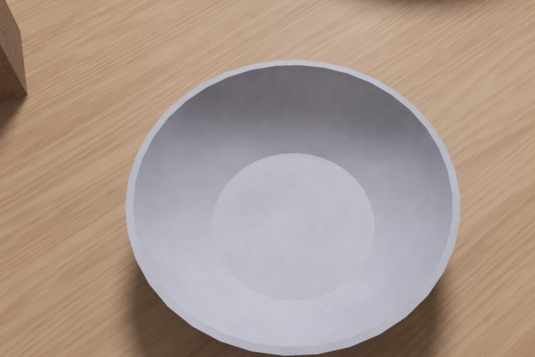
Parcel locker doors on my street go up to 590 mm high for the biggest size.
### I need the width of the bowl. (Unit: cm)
13.3

